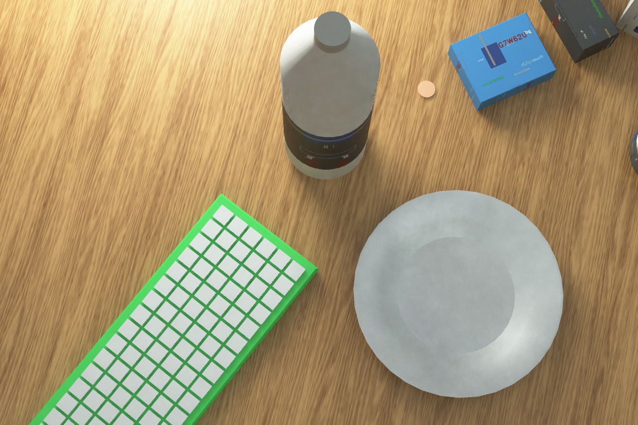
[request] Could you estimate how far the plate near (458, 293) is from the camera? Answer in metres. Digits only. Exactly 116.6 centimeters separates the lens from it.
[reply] 1.166
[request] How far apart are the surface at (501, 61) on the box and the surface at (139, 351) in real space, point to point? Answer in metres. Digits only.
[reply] 0.487
